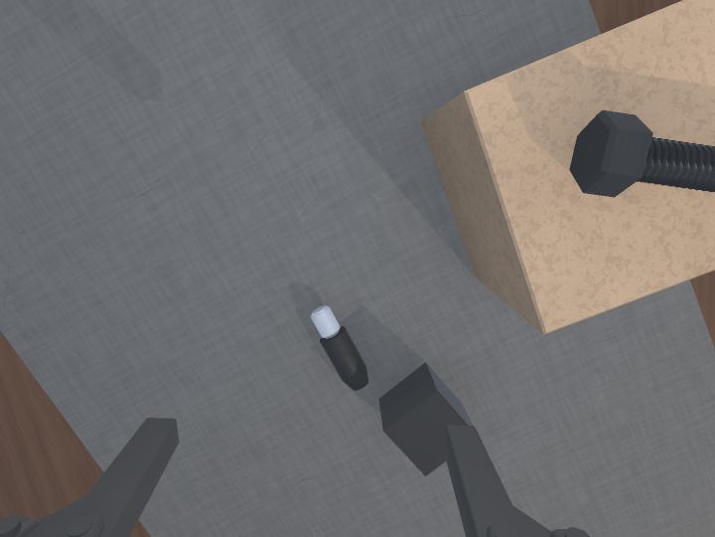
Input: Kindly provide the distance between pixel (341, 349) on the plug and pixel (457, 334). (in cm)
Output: 5.9 cm
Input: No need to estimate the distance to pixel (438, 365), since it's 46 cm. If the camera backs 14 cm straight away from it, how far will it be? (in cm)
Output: 60 cm
